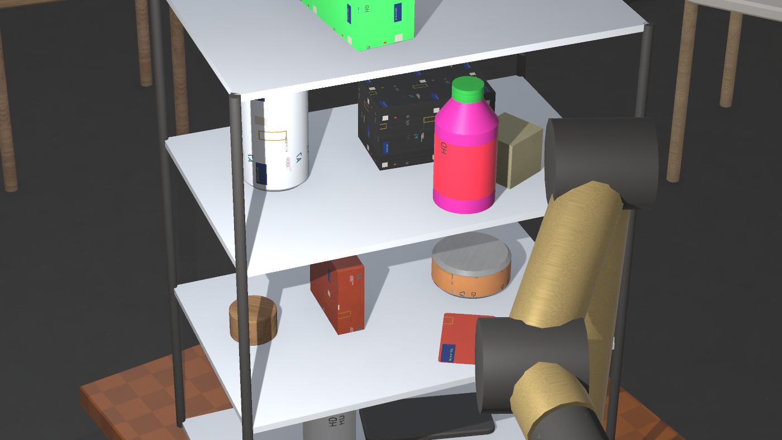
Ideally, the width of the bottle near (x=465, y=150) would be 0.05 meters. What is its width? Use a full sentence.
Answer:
Edge to edge, the bottle near (x=465, y=150) spans 0.06 meters.
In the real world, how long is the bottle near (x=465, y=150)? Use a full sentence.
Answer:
Along its longest axis, the bottle near (x=465, y=150) measures 0.13 meters.
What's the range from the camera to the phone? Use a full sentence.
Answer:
Seen from the camera, the phone lies at a depth of 2.08 meters.
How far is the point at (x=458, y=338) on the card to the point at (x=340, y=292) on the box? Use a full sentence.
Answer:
The vector from the point at (x=458, y=338) on the card to the point at (x=340, y=292) on the box has a length of 0.13 meters.
